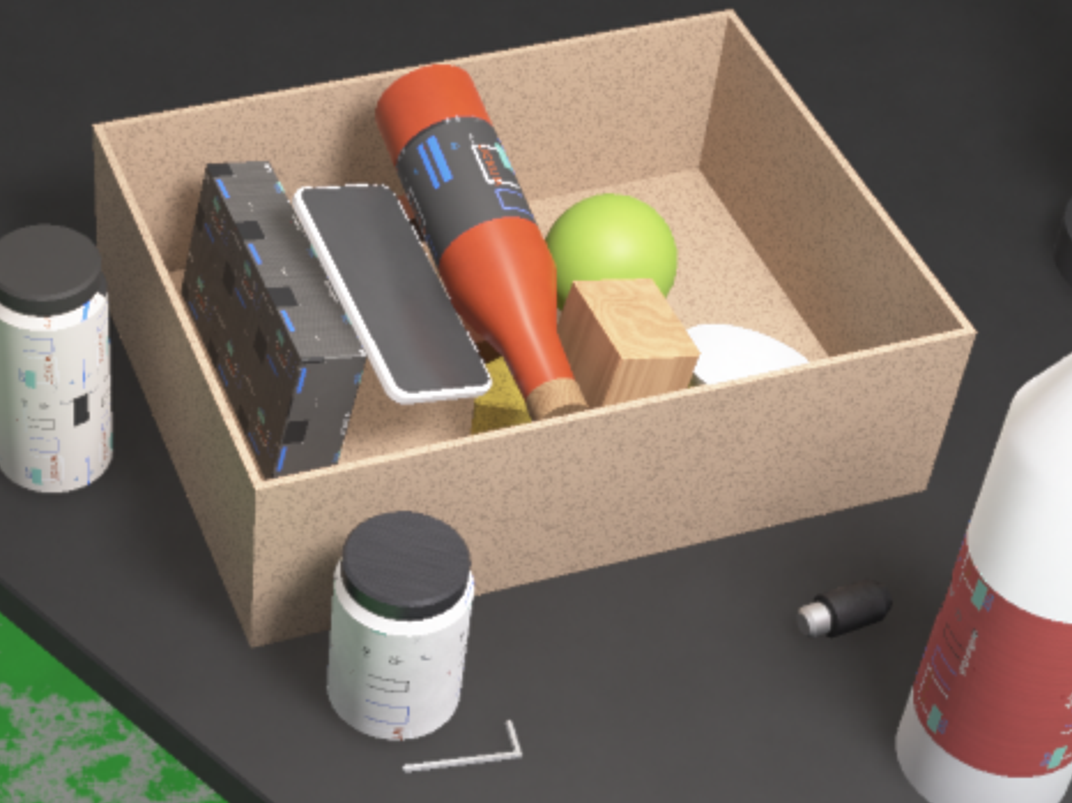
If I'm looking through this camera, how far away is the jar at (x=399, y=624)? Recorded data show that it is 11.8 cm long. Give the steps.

True span ≈ 11.8 cm, as given
Opposite edges: (391, 738), (409, 511)
Span in the image = √((409 − 391)² + (738 − 511)²) = 228 px
Focal length ≈ 2460 px
Distance from the camera = focal length × true span / span in the image = 2460 × 11.8 / 228 = 127.3 cm
